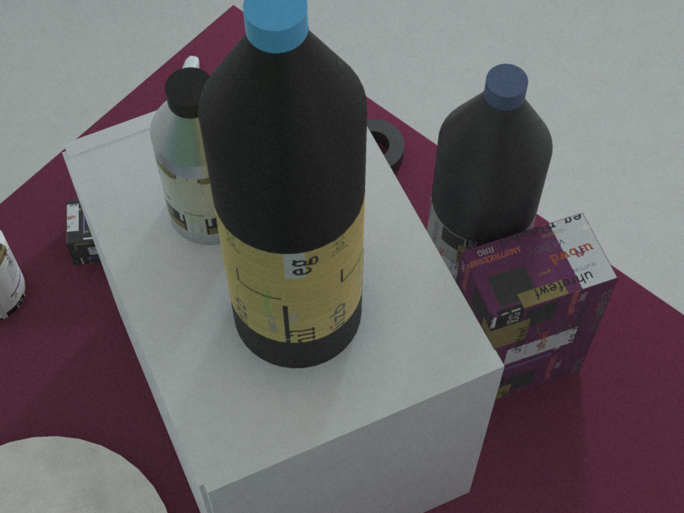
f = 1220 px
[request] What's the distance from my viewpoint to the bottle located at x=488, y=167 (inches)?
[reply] About 35.6 inches.
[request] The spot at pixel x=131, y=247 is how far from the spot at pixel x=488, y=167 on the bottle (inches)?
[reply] They're about 10.6 inches apart.
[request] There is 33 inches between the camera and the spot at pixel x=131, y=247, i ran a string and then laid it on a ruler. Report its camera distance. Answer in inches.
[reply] No need to estimate: it's 33 inches.
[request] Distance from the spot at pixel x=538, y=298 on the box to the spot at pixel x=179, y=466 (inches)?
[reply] I get 13.4 inches.
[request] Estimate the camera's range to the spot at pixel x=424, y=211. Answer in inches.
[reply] The camera is 45.3 inches from the spot at pixel x=424, y=211.
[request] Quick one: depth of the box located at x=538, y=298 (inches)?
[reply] 35.9 inches from the camera.
